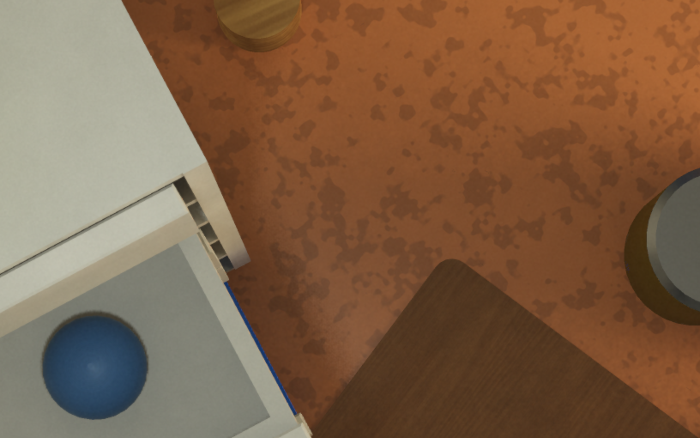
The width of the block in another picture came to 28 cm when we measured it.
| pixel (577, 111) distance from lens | 140.1 cm |
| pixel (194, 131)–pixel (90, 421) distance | 33.1 cm |
